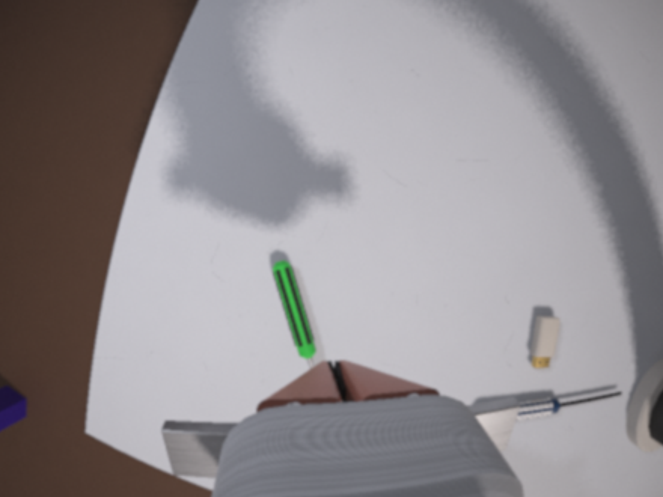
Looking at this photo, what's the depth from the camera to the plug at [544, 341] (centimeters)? 23 centimeters.
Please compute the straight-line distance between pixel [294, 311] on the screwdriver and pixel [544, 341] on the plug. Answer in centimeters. 18 centimeters.
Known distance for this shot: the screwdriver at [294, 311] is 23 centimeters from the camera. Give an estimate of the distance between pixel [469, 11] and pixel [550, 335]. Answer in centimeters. 25 centimeters.
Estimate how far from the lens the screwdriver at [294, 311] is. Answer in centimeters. 23 centimeters.
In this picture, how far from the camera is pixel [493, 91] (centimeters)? 24 centimeters.
